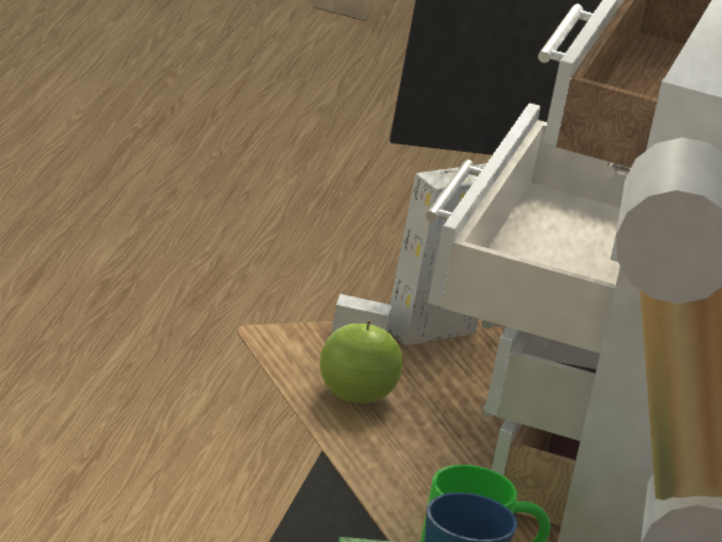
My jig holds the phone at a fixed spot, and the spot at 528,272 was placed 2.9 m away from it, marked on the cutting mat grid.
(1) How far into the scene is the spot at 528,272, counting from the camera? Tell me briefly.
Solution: Relative to the camera, the spot at 528,272 sits at a depth of 2.9 m.
